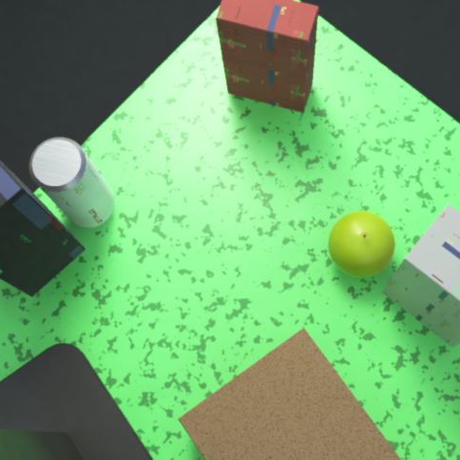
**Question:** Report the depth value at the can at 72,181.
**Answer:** 0.723 m

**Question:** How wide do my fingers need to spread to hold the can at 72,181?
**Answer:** 0.052 m

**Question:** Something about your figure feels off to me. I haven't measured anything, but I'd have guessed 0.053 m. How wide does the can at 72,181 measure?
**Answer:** 0.052 m

